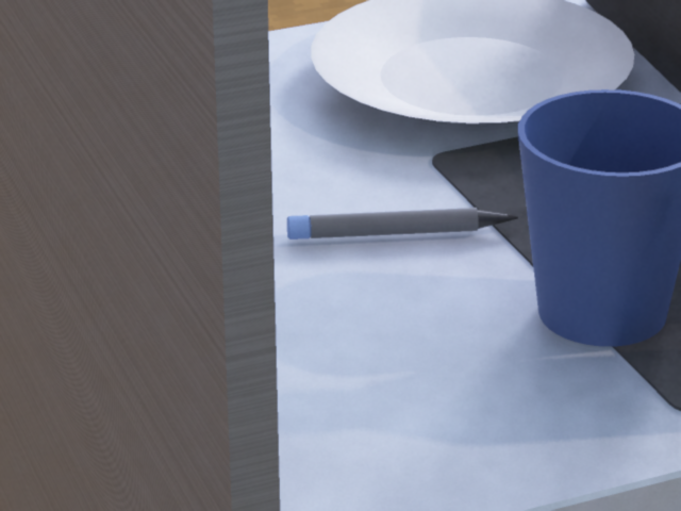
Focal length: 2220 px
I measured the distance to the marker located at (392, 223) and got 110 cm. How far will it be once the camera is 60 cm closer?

Going by the figure you gave, it's 50 cm.

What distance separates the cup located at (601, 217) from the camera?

The depth is 97.2 cm.

